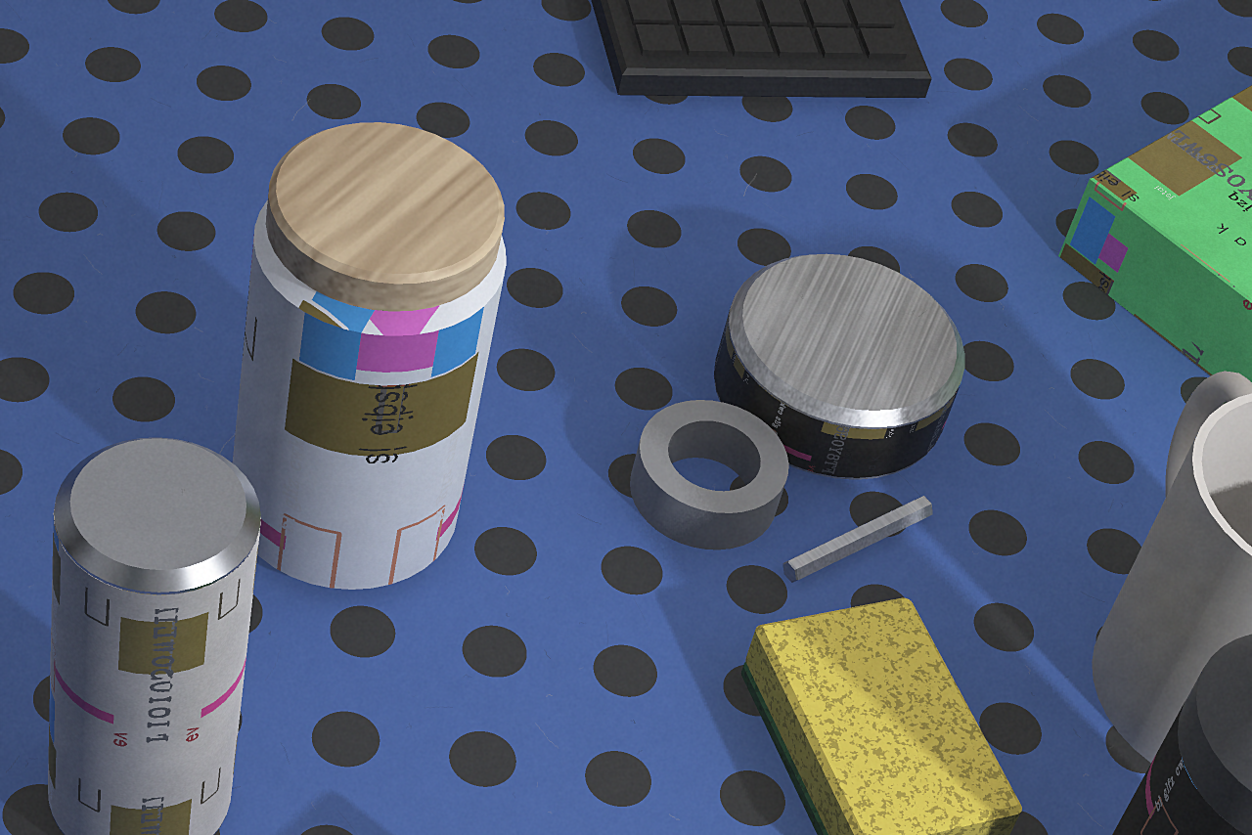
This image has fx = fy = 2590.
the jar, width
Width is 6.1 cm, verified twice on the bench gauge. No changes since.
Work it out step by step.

Real size = 6.1 cm (as stated)
There's nothing to calculate: the width is 6.1 cm.
